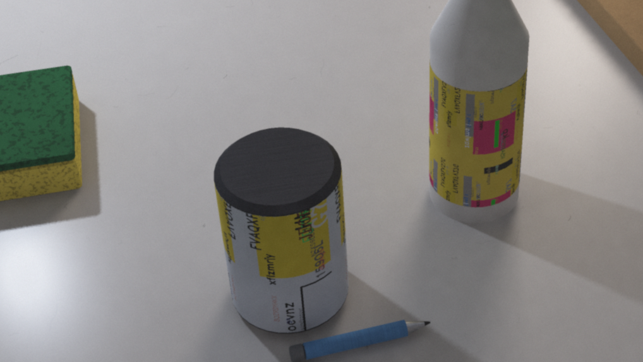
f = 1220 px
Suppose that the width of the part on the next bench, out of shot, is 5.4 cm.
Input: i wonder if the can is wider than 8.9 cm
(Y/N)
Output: N
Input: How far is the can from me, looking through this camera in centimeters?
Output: 68.7 cm
